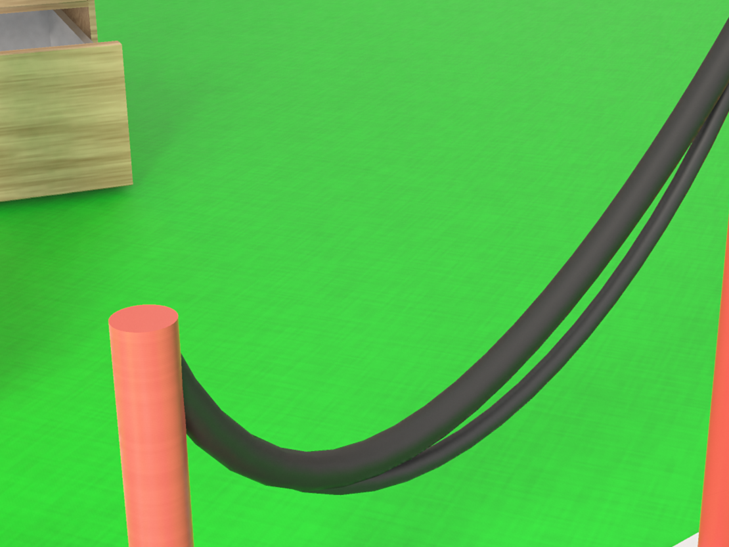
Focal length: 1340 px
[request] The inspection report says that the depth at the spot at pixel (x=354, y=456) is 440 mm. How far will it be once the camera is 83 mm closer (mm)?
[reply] 357 mm.
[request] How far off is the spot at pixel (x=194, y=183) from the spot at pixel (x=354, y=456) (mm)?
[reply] Around 819 mm.
